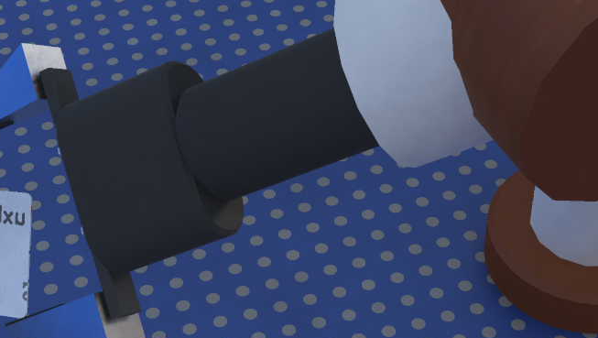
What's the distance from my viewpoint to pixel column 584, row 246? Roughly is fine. around 28 inches
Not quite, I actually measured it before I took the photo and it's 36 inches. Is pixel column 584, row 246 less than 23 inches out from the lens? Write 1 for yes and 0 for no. 0
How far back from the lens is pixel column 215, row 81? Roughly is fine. around 24 inches
